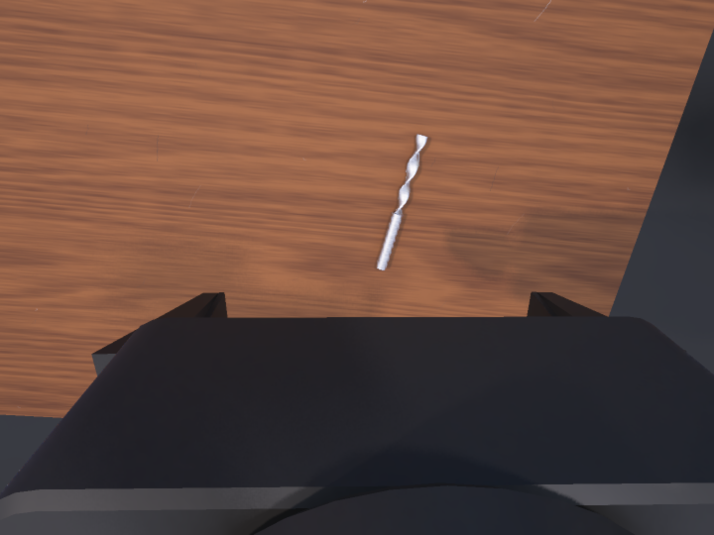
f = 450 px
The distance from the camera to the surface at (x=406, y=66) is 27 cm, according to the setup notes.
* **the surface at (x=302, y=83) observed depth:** 27.2 cm
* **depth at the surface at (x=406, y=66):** 27 cm
